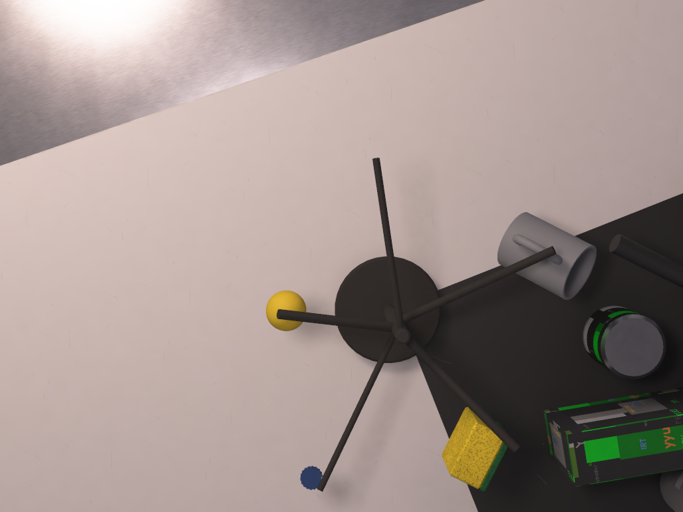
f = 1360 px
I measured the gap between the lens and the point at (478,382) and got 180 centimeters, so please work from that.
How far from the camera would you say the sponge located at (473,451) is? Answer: 151 centimeters
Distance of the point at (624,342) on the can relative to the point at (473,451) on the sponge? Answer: 28 centimeters
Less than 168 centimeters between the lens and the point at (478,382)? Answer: no
